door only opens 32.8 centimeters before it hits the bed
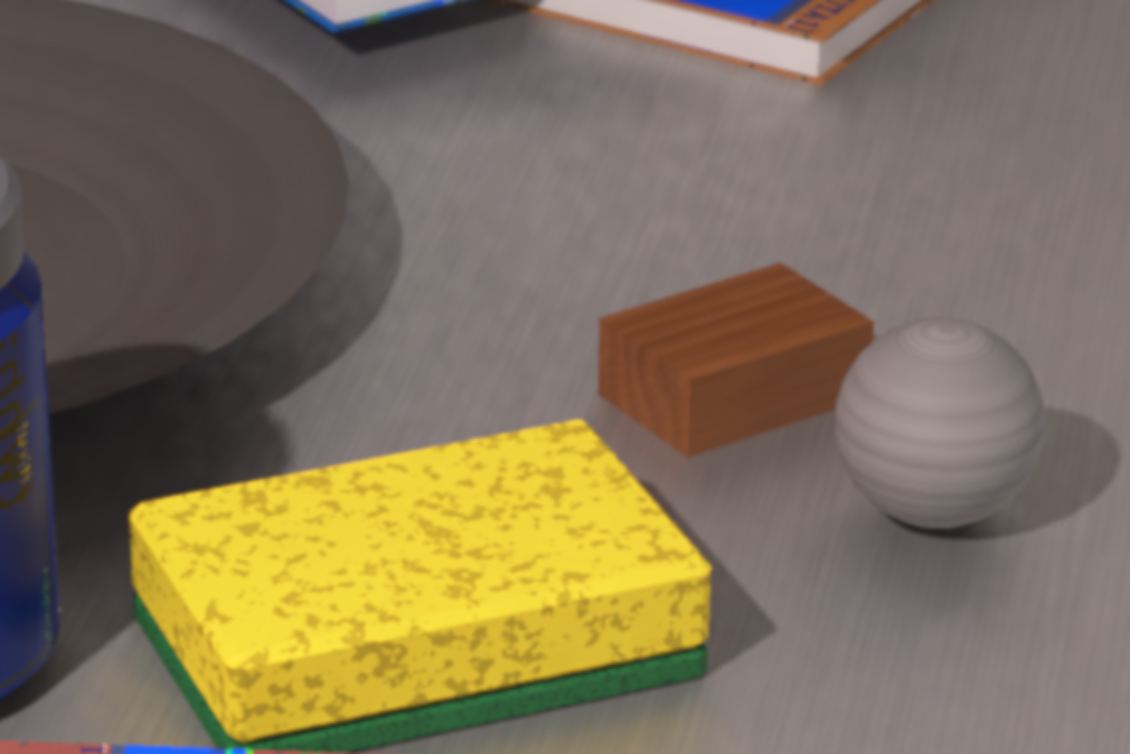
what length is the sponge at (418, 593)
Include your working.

Depth ≈ 77.1 cm
Edge pixels: (153, 645), (690, 542)
Apparent size = √((690 − 153)² + (645 − 542)²) = 547 px
Focal length ≈ 4300 px
Real size = depth × apparent size ÷ focal length = 77.1 × 547 ÷ 4300 = 9.8 cm
